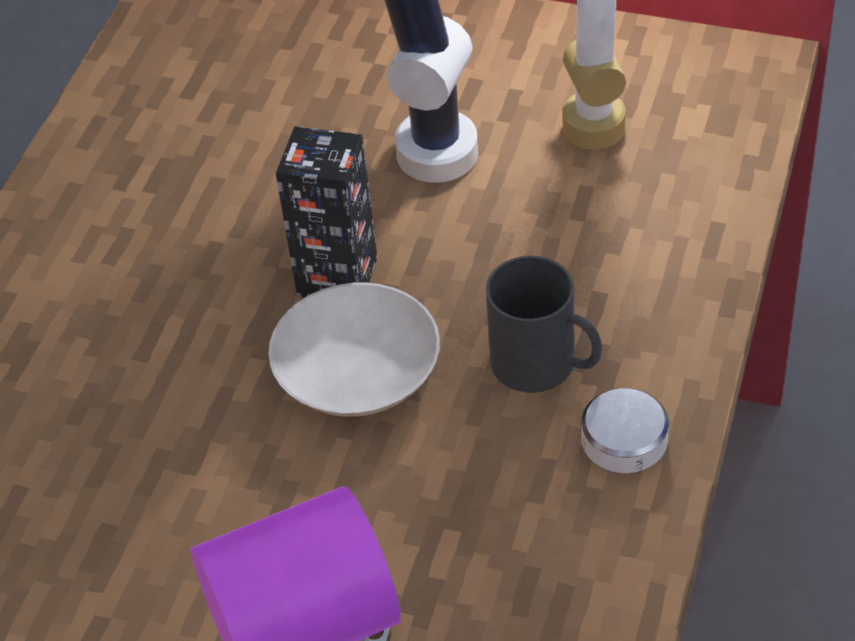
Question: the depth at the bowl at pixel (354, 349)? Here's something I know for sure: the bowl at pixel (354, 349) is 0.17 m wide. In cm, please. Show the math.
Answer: True size ≈ 17.0 cm, as given
Edges: (269, 349), (438, 349)
Size in pixels = 438 - 269 = 169 px
Focal length ≈ 1840 px
Depth = focal length · true size / size in pixels = 1840 · 17.0 / 169 = 185.1 cm
